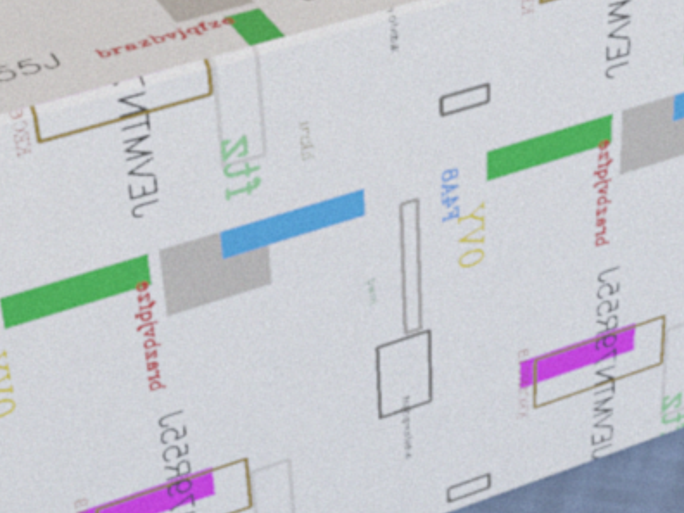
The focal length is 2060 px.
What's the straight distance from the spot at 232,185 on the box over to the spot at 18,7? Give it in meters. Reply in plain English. About 0.031 m, straight-line.
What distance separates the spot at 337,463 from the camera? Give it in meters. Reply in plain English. Roughly 0.259 m from the viewpoint.
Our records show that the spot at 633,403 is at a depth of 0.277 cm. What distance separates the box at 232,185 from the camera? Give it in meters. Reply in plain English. Maybe 0.229 m.
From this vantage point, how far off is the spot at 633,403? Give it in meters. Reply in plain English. 0.277 cm can't be right. It looks like about 0.277 m.
